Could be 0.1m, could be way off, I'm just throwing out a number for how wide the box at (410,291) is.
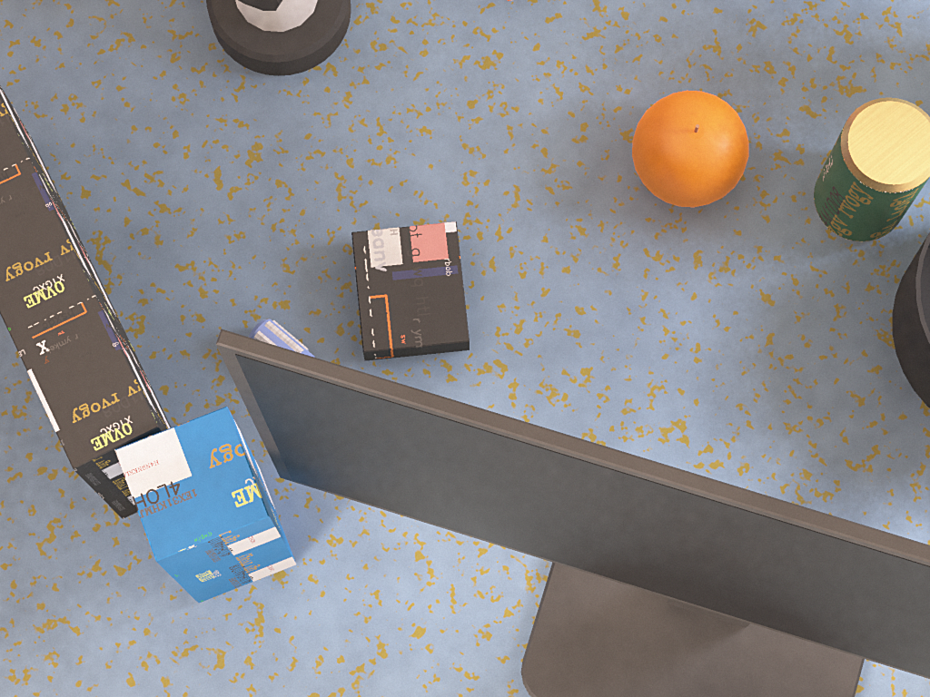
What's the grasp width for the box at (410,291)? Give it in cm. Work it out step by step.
Depth ~ 148.0 cm
Endpoints: (358, 296), (464, 285)
Size in pixels = sqrt((464 - 358)**2 + (296 - 285)**2) = 107 px
Focal length ~ 2130 px
Physical size = depth * size in pixels / focal length = 148.0 * 107 / 2130 = 7.4 cm
